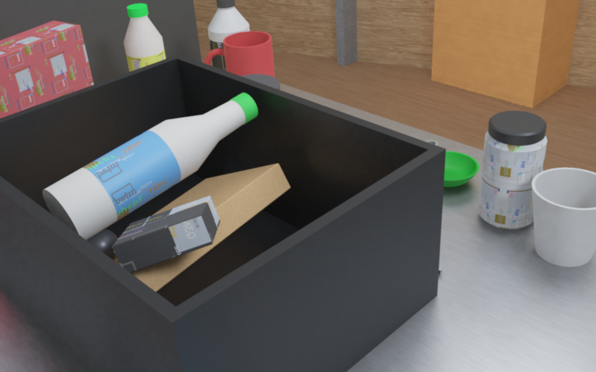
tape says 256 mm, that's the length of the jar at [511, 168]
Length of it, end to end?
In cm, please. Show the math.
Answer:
True size = 25.6 cm (as stated)
There's nothing to calculate: the length is 25.6 cm.
